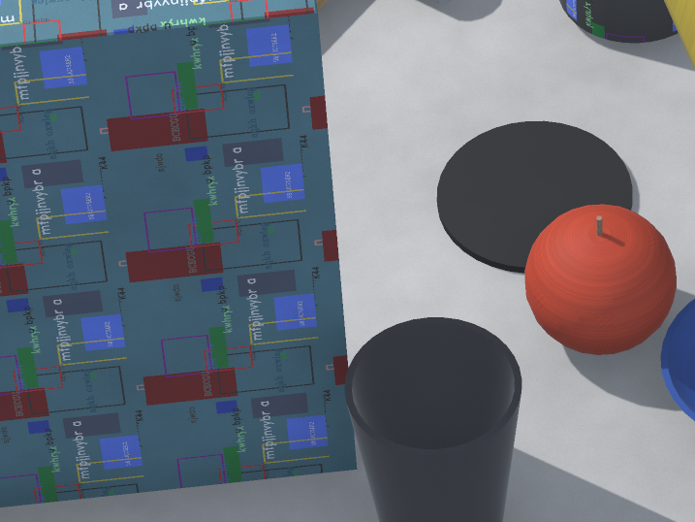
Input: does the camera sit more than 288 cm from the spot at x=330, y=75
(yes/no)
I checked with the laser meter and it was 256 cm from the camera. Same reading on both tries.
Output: no
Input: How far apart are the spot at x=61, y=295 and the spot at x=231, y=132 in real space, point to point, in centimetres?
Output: 14 cm
